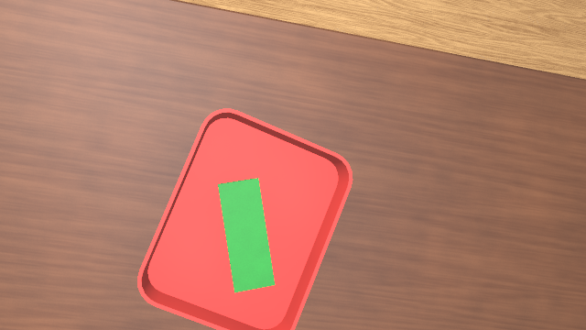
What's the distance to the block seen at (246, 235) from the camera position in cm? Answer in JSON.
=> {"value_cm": 36.8}
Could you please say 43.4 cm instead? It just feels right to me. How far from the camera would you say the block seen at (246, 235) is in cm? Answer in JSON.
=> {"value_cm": 36.8}
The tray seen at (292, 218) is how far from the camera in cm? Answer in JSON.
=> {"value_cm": 40.6}
